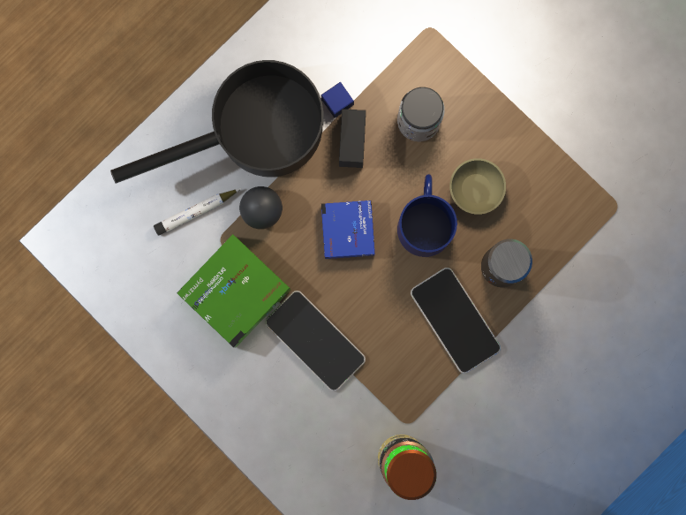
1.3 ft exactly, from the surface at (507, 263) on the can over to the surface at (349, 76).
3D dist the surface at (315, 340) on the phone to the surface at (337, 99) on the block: 1.2 ft
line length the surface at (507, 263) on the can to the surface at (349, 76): 1.3 ft
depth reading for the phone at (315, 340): 7.3 ft
